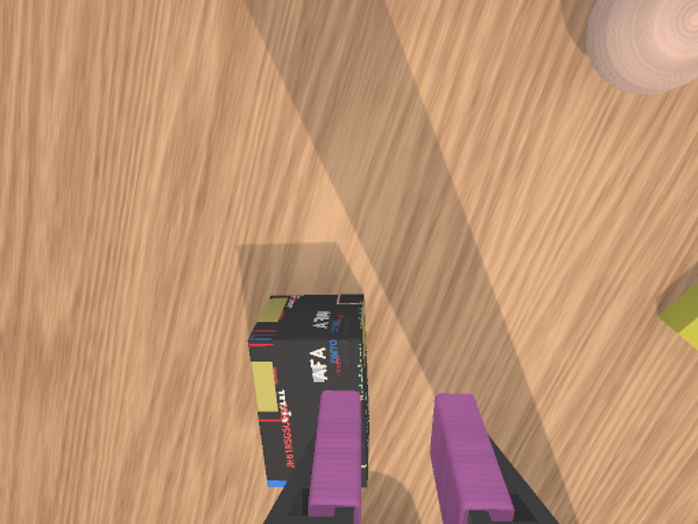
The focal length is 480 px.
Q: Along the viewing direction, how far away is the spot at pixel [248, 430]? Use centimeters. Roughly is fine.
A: 34
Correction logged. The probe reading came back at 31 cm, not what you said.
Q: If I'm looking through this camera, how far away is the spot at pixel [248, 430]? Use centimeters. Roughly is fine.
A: 31
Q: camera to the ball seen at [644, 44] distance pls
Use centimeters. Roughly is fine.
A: 18
